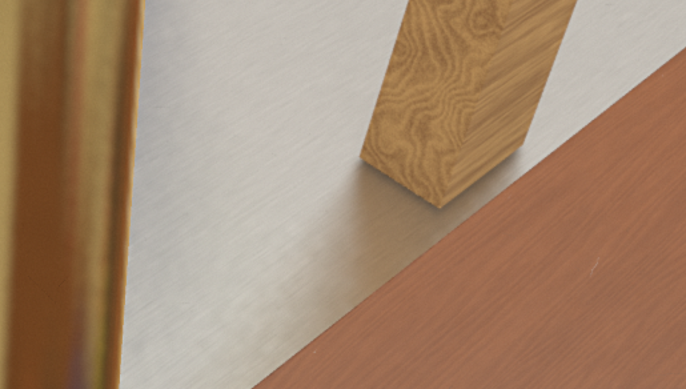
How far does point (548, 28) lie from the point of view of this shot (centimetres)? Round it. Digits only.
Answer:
229
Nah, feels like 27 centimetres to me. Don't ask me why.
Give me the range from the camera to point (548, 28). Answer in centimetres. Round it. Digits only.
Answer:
229
